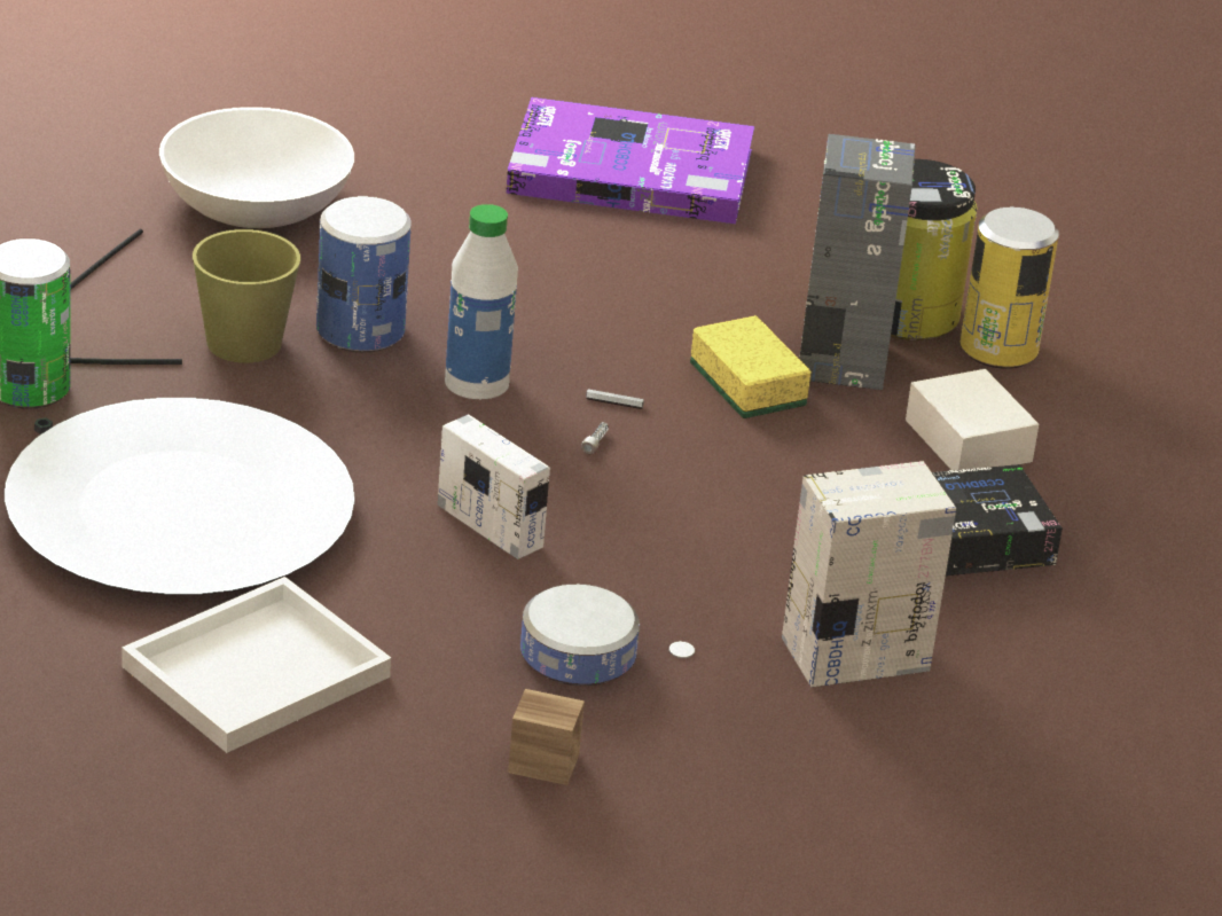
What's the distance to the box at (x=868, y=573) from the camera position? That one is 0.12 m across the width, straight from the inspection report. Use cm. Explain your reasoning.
Real size = 12.0 cm (your figure)
Edges: (792, 563), (942, 583)
Size in the image = √((942 - 792)² + (583 - 563)²) = 151 px
Focal length ≈ 3540 px
Distance = focal length · real size / size in the image = 3540 · 12.0 / 151 = 281.3 cm
